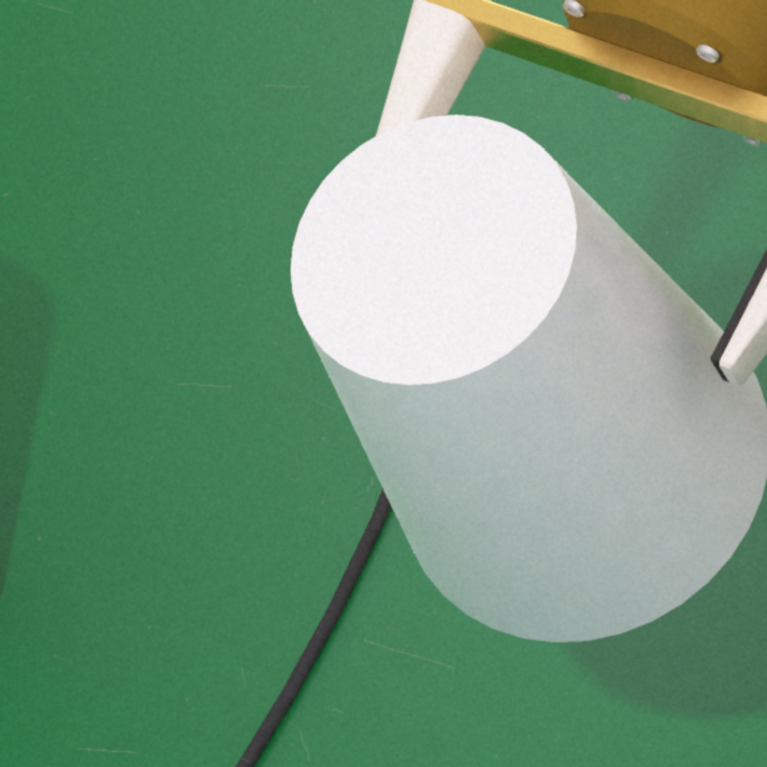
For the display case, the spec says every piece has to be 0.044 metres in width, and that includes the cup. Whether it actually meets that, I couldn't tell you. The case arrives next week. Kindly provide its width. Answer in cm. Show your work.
Distance from the camera ≈ 96.7 cm
Opposite edges: (366, 452), (685, 292)
Size in the image = √((685 - 366)² + (452 - 292)²) = 357 px
Focal length ≈ 4490 px
True size = distance from the camera × size in the image / focal length = 96.7 × 357 / 4490 = 7.7 cm
